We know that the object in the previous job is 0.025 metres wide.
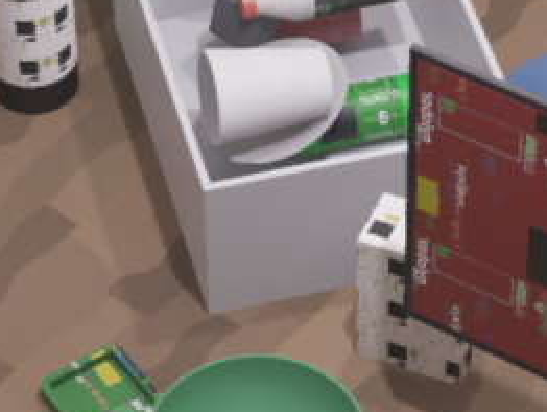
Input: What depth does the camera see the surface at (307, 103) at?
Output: Along the camera's viewing axis, the surface at (307, 103) is 3.03 metres out.
